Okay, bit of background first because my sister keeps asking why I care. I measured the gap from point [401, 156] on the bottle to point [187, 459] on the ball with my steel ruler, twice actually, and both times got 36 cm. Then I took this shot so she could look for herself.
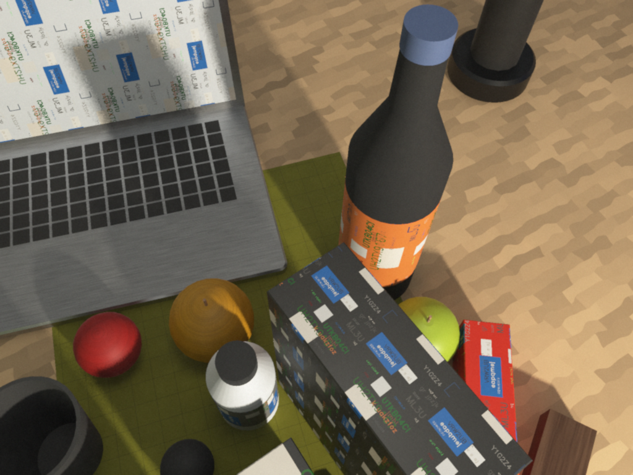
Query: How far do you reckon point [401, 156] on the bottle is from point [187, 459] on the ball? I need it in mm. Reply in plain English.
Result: It comes to 360 millimeters.
